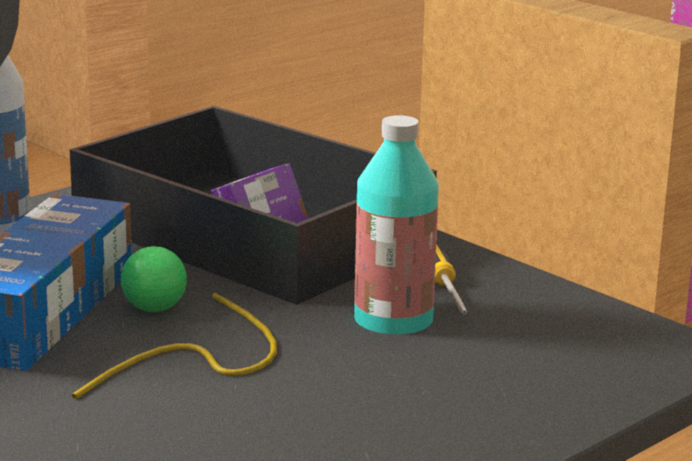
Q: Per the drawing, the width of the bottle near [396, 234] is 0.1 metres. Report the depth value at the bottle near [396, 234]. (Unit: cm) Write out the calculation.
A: Real size = 10.0 cm (from the question)
Opposite edges: (357, 223), (437, 226)
Apparent size = √((437 − 357)² + (226 − 223)²) = 80 px
Focal length ≈ 1600 px
Depth = focal length × real size ÷ apparent size = 1600 × 10.0 ÷ 80 = 200.0 cm
